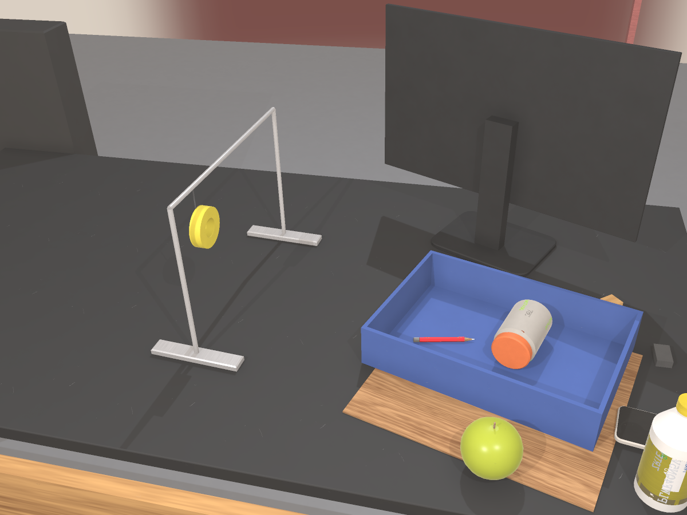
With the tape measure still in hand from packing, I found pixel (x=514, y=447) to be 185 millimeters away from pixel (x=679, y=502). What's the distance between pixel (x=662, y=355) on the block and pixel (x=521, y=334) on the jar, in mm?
I get 209 millimeters.

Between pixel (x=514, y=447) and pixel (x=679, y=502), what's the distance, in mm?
The answer is 185 millimeters.

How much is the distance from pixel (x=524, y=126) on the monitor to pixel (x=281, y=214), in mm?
It comes to 441 millimeters.

